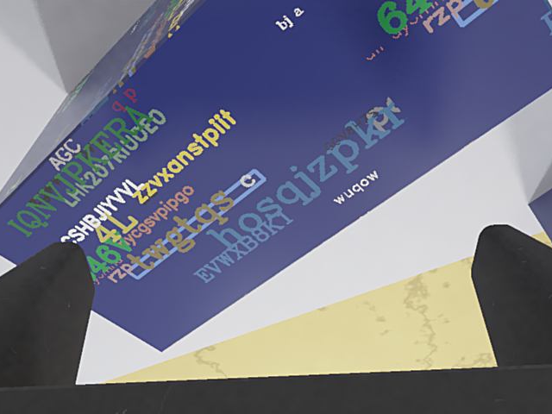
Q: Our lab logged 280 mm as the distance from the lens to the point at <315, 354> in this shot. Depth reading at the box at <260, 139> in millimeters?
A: About 114 mm
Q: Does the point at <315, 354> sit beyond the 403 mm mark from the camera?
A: No
